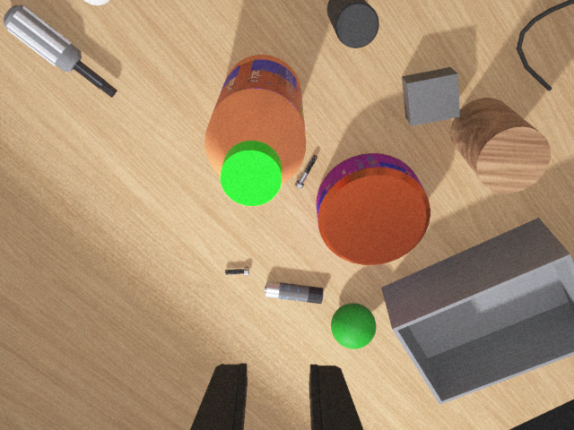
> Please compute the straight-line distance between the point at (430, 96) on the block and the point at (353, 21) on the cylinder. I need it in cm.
Approximately 9.7 cm.
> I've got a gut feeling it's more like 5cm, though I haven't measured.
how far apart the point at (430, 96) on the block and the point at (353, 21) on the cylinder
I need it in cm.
Approximately 9.7 cm.
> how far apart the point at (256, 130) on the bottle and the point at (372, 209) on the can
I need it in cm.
Approximately 15 cm.
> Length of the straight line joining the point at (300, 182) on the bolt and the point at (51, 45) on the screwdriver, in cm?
Approximately 19.8 cm.
